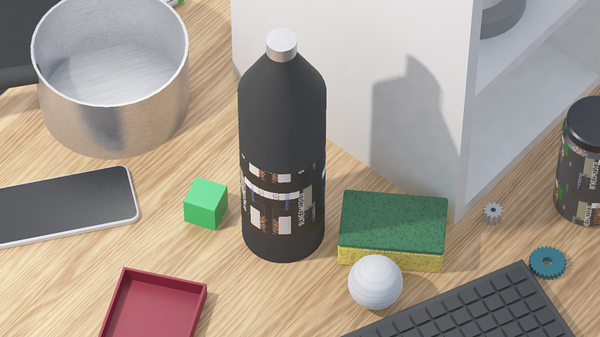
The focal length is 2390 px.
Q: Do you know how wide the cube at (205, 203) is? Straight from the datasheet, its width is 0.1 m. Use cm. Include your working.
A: Real size = 10.0 cm (as stated)
So the width is 10.0 cm.
